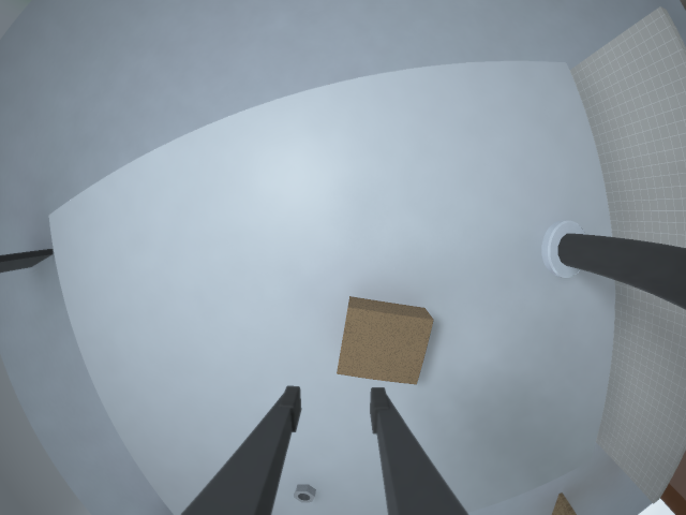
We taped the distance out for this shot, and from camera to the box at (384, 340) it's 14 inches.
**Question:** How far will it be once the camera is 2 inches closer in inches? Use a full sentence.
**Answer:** That would be 12 inches.

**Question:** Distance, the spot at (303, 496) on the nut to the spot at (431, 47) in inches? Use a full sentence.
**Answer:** Measured point to point, the spot at (303, 496) on the nut and the spot at (431, 47) are 68.2 inches apart.

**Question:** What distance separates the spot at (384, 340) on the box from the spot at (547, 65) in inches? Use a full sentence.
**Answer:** The 3D distance between the spot at (384, 340) on the box and the spot at (547, 65) comes to 20.6 inches.

